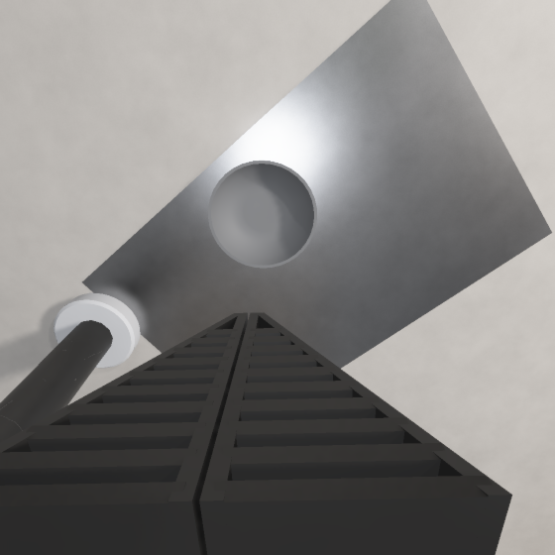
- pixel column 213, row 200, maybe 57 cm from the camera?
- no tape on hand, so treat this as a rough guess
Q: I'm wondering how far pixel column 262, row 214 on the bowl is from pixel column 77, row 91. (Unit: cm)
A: 20 centimetres
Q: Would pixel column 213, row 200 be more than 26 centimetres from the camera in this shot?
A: Yes
